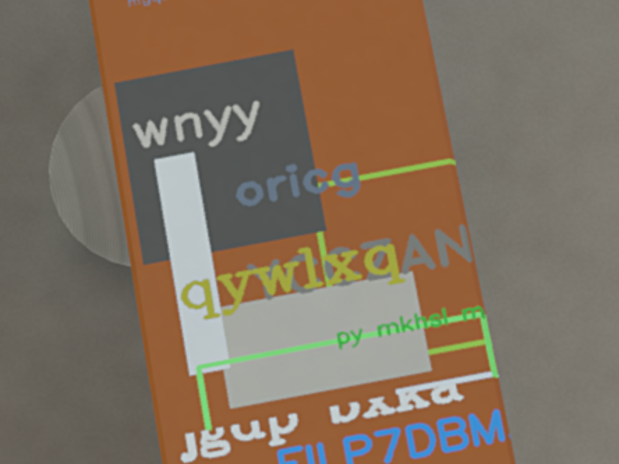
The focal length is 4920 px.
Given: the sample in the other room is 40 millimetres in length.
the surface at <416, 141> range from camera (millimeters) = 777
